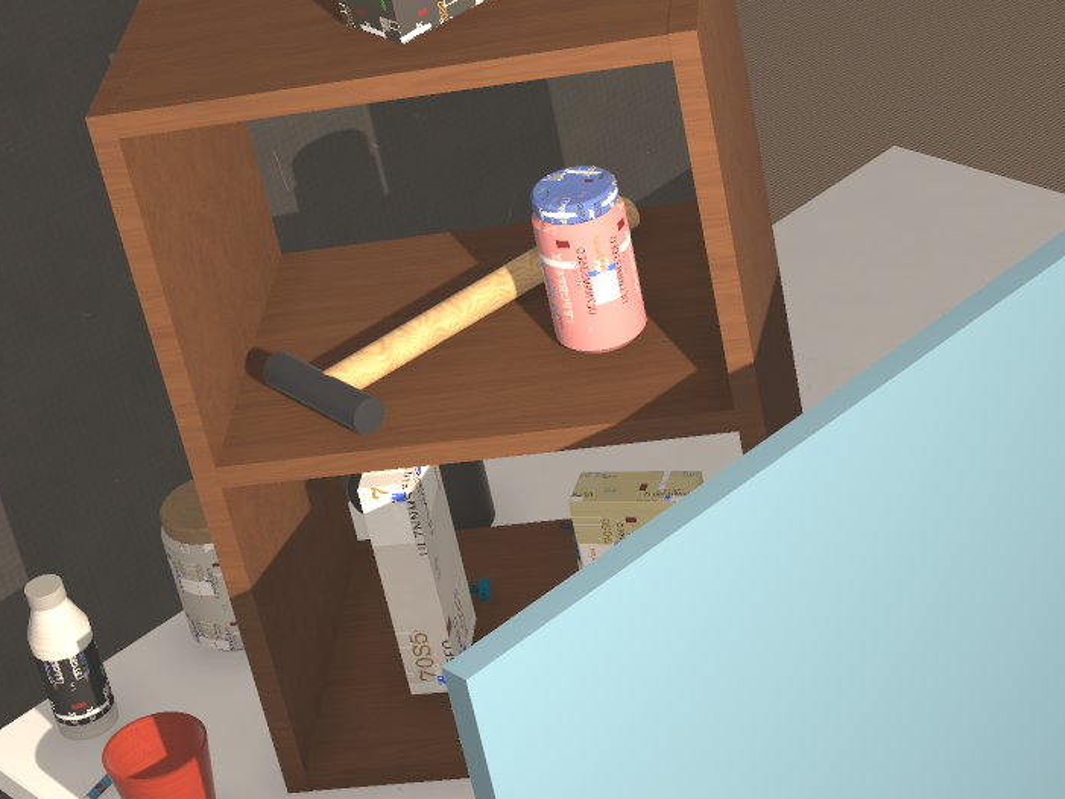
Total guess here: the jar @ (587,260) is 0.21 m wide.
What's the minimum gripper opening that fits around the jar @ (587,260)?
0.06 m
